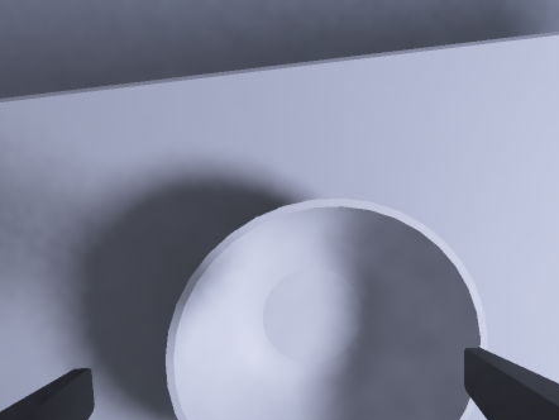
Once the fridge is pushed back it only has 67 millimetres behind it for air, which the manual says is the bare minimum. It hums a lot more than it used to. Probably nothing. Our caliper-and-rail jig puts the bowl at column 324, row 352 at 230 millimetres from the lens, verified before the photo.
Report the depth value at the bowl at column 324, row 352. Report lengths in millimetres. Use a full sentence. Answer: The range from the camera to the bowl at column 324, row 352 is 230 millimetres.
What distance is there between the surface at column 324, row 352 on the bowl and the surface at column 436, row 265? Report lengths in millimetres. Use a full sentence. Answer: From the surface at column 324, row 352 on the bowl to the surface at column 436, row 265 it is 75 millimetres.
